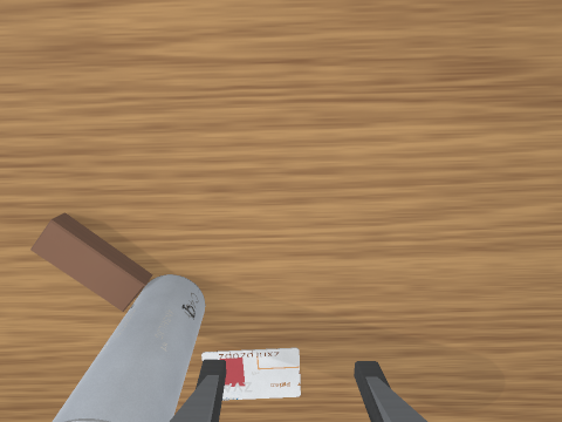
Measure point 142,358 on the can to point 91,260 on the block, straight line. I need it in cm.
Straight line: 9.8 cm.
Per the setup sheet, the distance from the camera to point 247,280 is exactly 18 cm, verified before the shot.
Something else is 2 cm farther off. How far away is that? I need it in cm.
That would be 20 cm.
